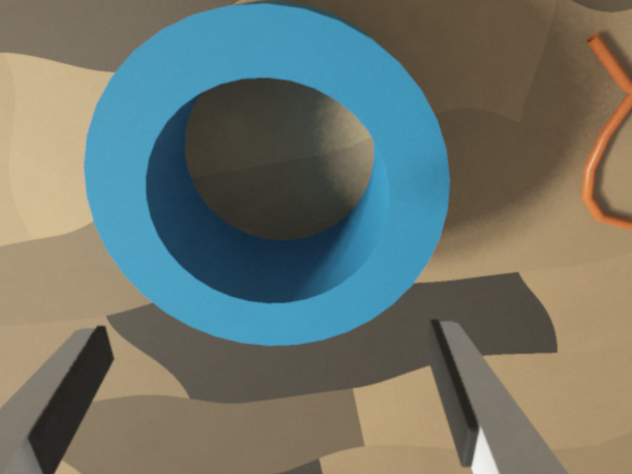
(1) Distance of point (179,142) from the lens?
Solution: 183 millimeters
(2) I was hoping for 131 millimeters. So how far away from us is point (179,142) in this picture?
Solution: 183 millimeters
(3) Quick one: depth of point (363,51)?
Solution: 131 millimeters
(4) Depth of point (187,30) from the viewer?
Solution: 129 millimeters
